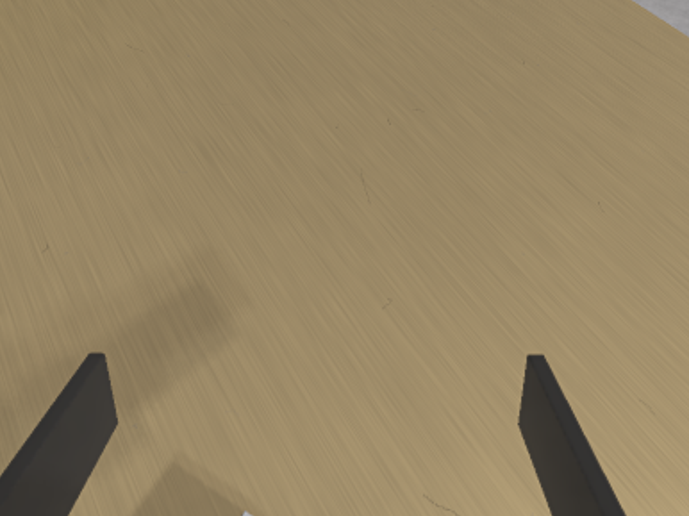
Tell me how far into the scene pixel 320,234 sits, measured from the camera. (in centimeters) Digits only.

31.1

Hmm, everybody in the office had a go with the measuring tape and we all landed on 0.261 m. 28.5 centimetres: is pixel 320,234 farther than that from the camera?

No

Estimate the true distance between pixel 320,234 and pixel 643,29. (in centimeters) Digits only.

28.7

